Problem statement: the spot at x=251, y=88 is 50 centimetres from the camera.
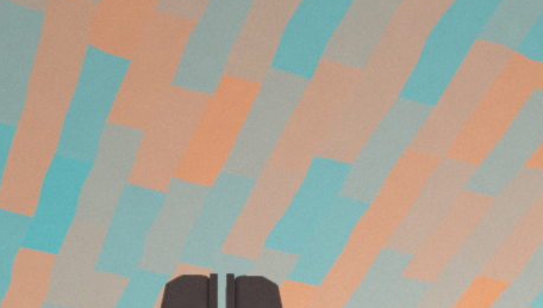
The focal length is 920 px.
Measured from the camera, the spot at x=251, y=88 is 50 centimetres away.
